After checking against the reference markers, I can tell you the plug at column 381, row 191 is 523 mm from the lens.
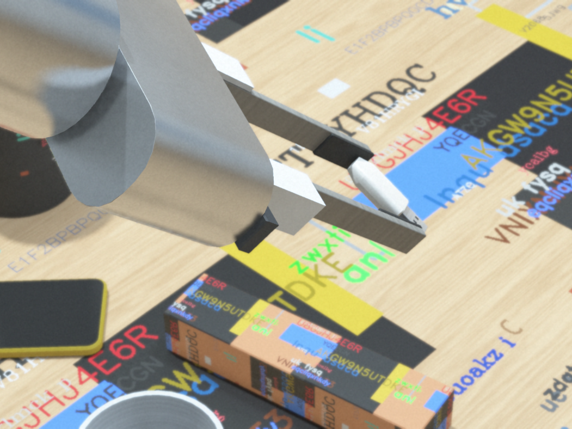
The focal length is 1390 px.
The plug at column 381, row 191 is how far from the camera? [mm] It's 523 mm, as stated.
